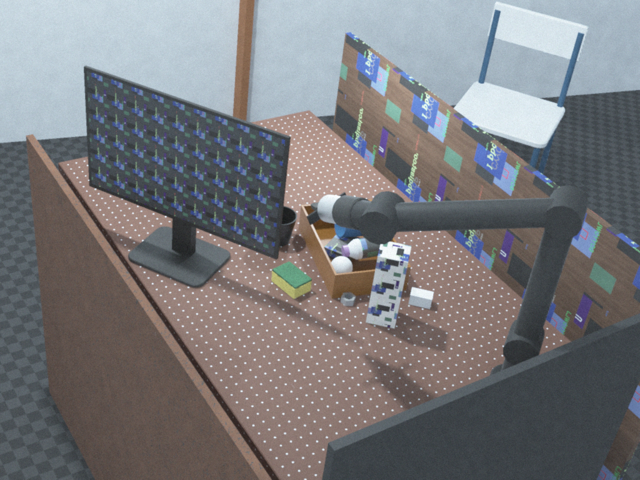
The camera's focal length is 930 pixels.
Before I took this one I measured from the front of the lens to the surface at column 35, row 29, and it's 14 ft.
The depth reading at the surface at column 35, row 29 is 14 ft.
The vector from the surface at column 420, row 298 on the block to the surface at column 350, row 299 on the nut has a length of 0.6 ft.
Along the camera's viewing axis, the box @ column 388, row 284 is 7.4 ft out.
